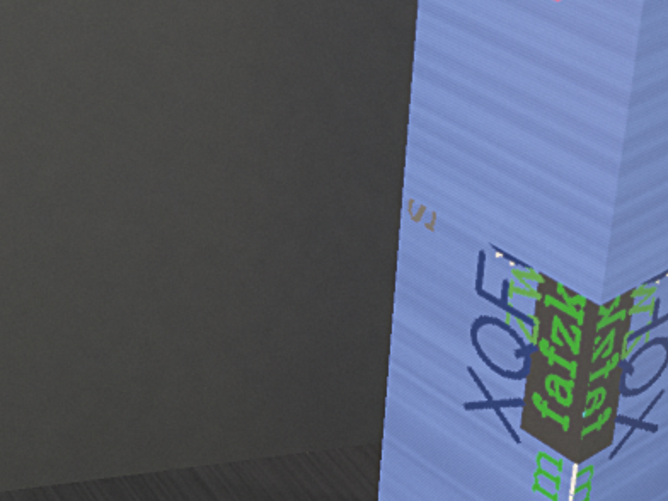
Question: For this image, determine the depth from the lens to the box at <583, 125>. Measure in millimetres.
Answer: 312 mm

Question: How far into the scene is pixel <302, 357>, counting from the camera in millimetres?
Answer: 423 mm

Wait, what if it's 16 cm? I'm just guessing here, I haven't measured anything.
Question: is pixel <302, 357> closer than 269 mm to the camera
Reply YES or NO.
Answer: NO

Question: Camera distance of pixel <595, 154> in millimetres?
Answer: 313 mm

